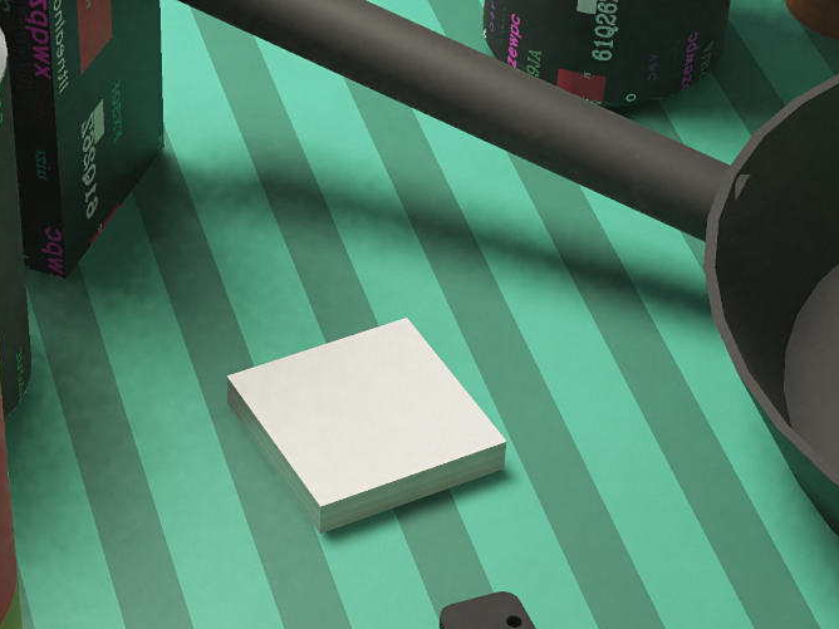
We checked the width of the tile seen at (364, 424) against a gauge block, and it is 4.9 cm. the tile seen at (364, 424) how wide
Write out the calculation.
Real size ≈ 4.9 cm (your figure)
No estimate is needed, so the answer is 4.9 cm.
